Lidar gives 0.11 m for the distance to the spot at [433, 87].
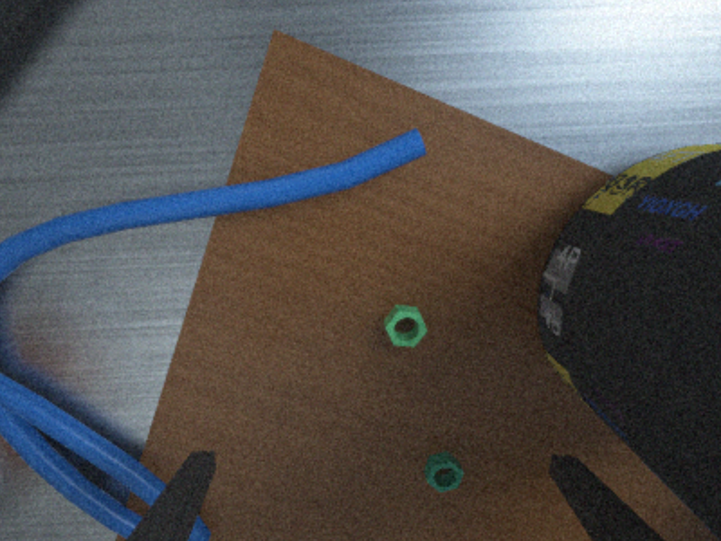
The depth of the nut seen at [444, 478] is 0.14 m.
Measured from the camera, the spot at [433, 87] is 0.11 m away.
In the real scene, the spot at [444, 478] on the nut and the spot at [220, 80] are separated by 0.13 m, point to point.
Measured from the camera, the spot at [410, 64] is 0.11 m away.
